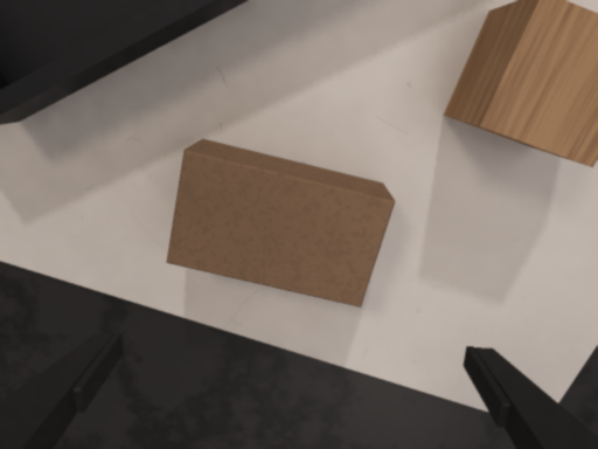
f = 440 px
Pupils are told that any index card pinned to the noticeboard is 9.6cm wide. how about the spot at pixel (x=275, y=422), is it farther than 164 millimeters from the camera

Yes

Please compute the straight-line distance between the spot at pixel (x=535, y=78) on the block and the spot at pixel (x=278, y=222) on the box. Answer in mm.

Around 91 millimeters, point to point.

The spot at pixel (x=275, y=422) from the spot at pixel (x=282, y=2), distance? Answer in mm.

Approximately 190 millimeters.

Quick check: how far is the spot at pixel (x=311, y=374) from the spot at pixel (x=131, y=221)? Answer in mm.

It comes to 109 millimeters.

